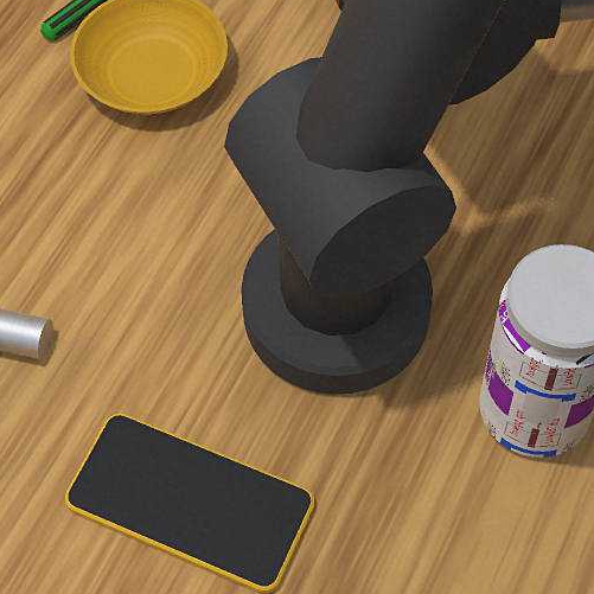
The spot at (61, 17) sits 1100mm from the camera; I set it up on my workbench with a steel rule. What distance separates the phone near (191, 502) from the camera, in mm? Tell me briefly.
Depth: 913 mm.
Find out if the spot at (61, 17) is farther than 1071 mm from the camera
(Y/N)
Y
